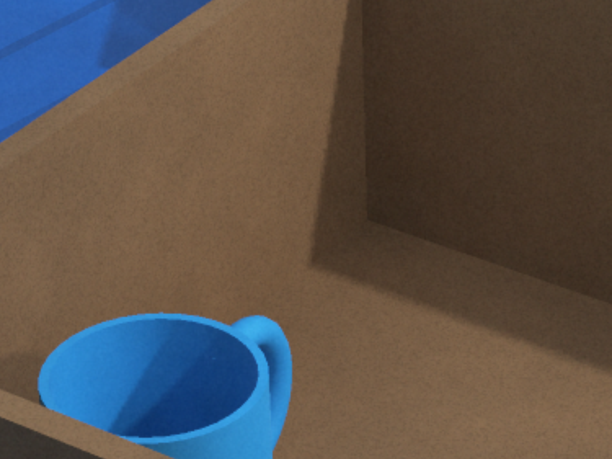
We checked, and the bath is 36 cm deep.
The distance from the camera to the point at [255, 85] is 116.5 cm.
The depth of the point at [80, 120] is 108.8 cm.
